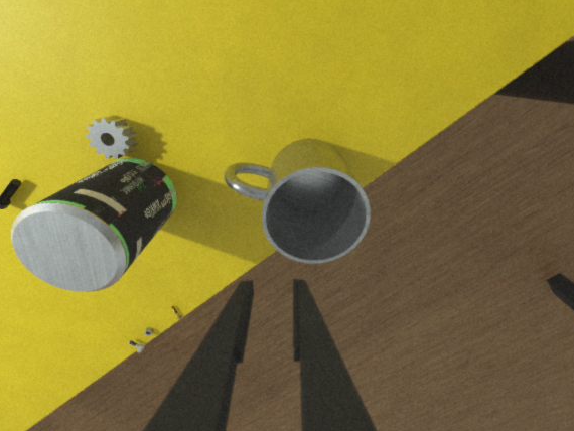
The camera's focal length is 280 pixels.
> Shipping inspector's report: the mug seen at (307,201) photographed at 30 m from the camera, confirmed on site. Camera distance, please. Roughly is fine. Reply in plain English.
About 30 centimeters, going by the photo. Is 30 m a typo?
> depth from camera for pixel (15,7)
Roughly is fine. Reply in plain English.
Looks like 23 centimeters.
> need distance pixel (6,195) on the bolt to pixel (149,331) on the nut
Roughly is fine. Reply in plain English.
Close to 22 centimeters.
